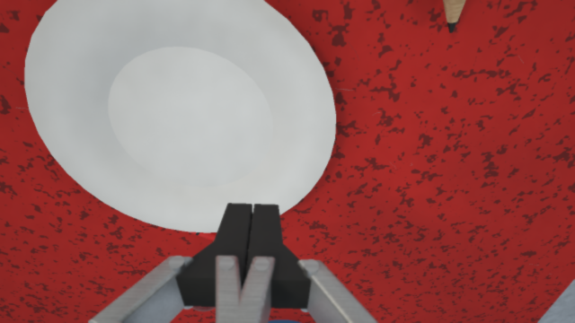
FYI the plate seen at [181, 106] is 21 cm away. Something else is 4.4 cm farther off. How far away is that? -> 25.4 cm
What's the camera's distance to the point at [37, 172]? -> 24.5 cm
